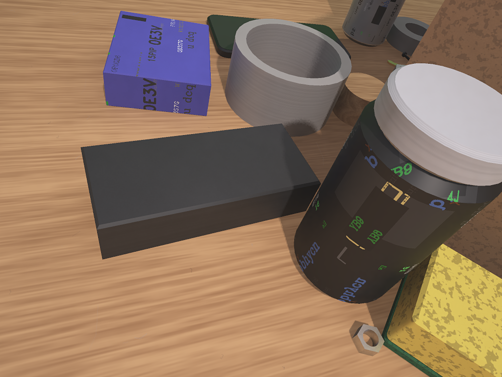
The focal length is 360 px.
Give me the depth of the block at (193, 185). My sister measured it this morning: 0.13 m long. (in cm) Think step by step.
Actual size = 13.0 cm (given)
Endpoints: (91, 203), (306, 161)
Size in the image = sqrt((306 - 91)**2 + (203 - 161)**2) = 219 px
Depth = focal length * actual size / size in the image = 360 * 13.0 / 219 = 21.4 cm
